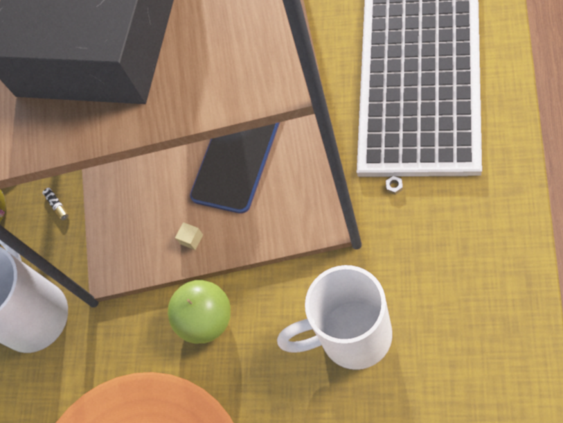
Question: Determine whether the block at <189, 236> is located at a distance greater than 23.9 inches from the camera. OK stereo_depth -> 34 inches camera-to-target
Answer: yes

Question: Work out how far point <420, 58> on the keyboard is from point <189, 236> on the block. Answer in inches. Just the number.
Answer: 13.2

